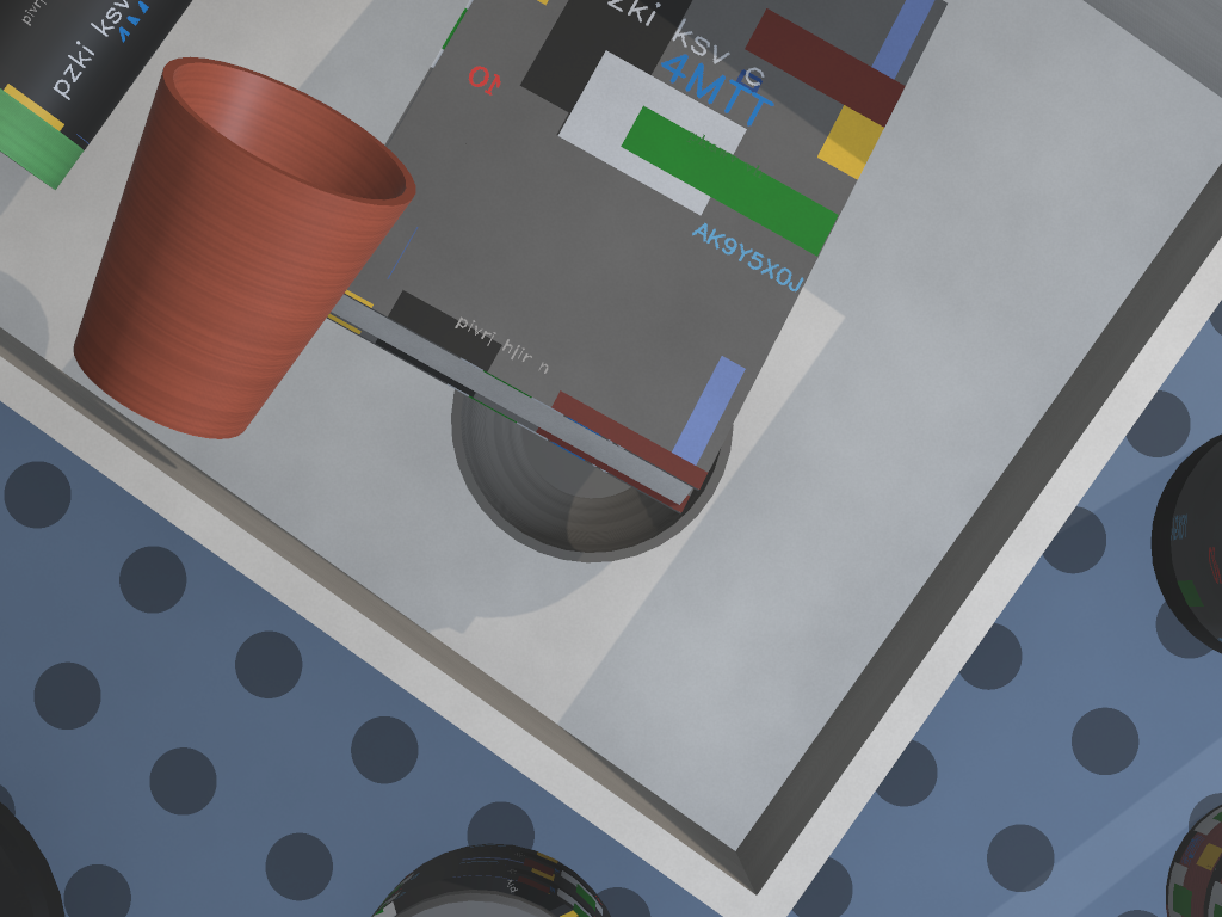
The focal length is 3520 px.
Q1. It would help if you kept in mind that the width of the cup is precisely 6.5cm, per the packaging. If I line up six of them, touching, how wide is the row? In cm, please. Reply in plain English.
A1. Going by the figure you gave, it's 39cm.

